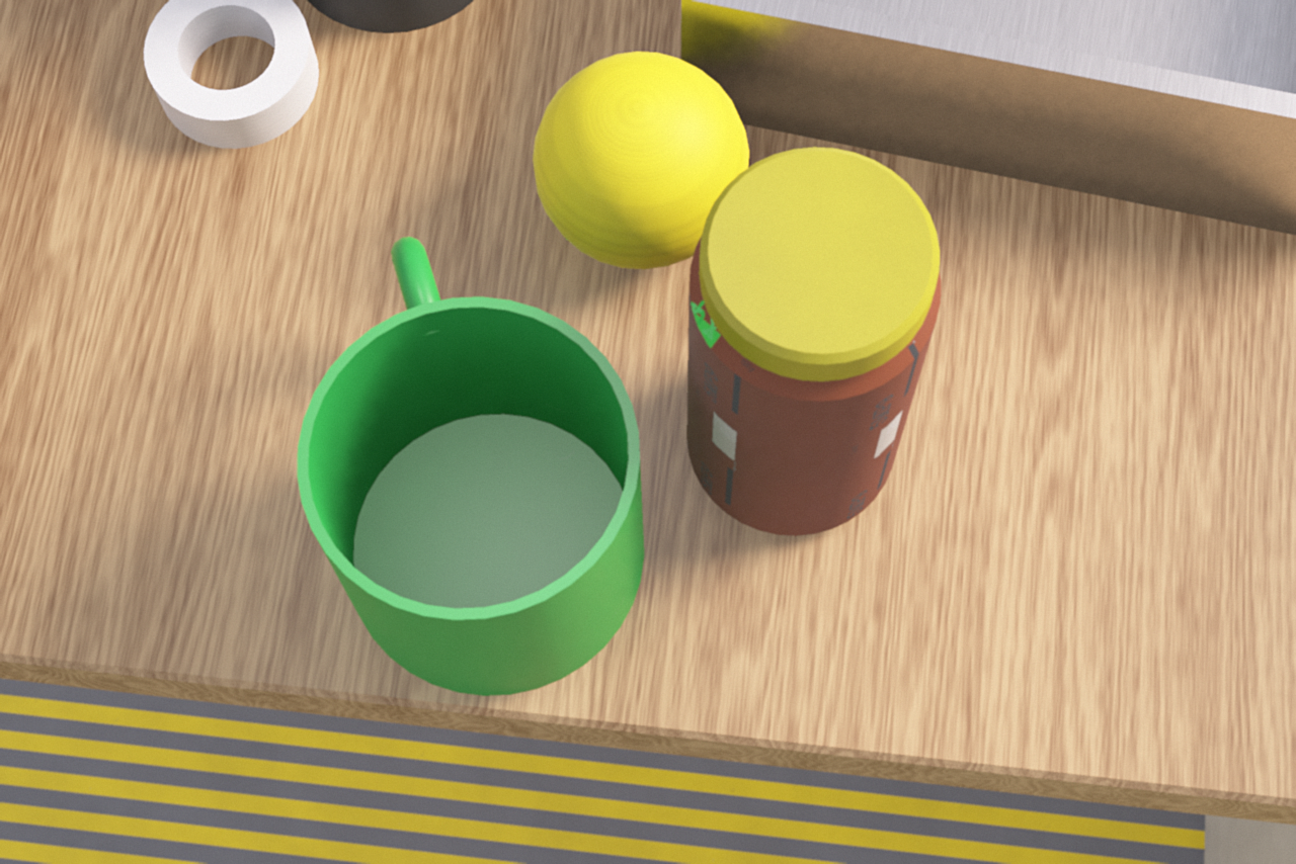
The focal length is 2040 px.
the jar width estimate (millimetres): 62
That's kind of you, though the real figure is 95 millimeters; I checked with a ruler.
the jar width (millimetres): 95
